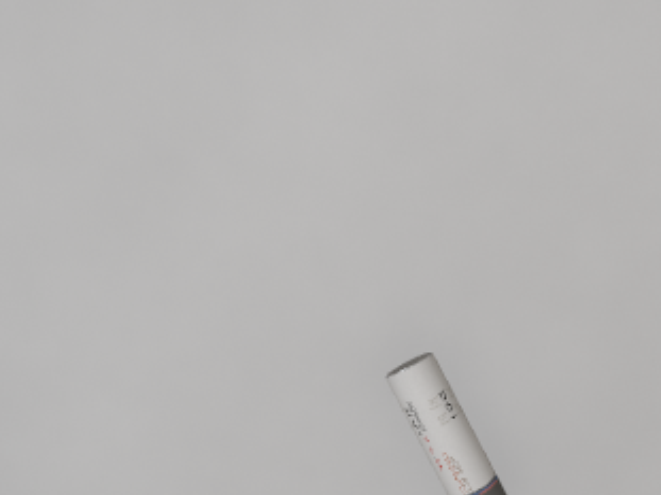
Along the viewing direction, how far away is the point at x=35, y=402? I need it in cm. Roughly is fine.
22 cm
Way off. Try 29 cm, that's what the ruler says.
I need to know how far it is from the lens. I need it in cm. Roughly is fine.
29 cm
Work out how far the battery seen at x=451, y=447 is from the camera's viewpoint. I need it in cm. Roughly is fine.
24 cm
